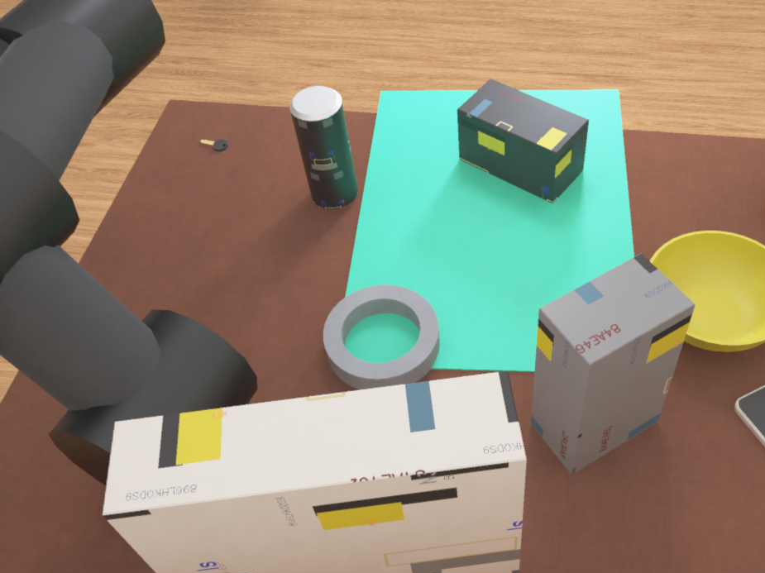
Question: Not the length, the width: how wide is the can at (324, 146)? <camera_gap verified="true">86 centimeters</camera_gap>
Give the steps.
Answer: Depth = 86.0 cm (your figure)
Edges: (300, 152), (349, 143)
Span in pixels = sqrt((349 - 300)**2 + (152 - 143)**2) = 50 px
Focal length ~ 830 px
Actual span = depth * span in pixels / focal length = 86.0 * 50 / 830 = 5.2 cm
